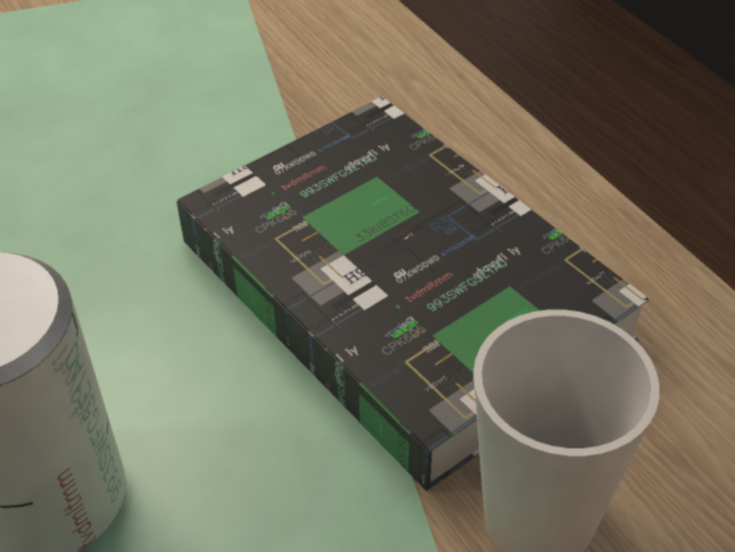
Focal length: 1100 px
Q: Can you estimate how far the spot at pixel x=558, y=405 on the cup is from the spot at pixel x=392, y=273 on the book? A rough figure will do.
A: roughly 11 centimeters
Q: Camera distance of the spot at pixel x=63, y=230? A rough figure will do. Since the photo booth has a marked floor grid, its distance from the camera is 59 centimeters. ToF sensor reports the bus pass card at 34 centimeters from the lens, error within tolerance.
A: 59 centimeters
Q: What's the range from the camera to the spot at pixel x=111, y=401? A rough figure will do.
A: roughly 51 centimeters
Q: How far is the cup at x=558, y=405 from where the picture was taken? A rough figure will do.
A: roughly 45 centimeters
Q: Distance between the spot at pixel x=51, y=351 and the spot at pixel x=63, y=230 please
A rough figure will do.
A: roughly 22 centimeters
